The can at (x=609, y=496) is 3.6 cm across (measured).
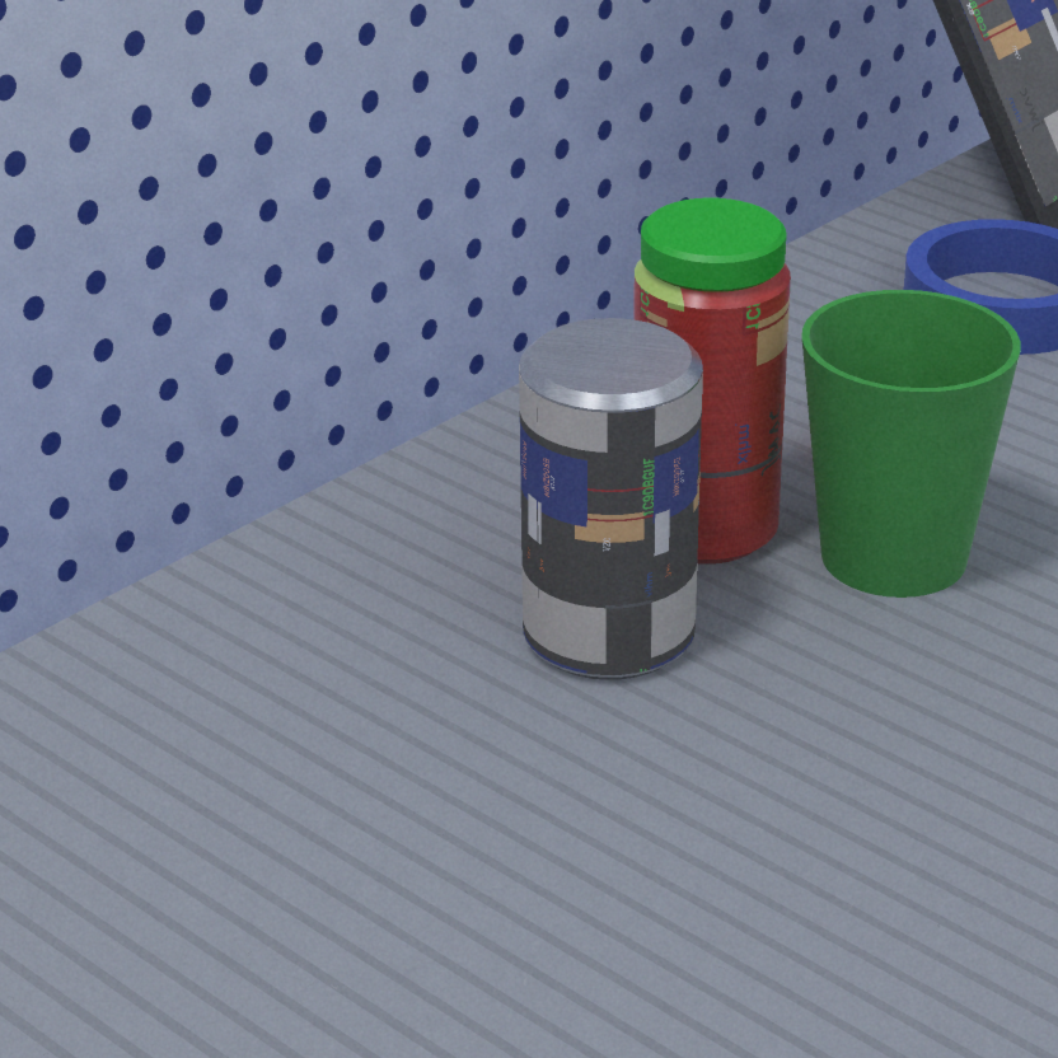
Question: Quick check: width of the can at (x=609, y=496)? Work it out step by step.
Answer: Real span = 3.6 cm (given)
There's nothing to calculate: the width is 3.6 cm.
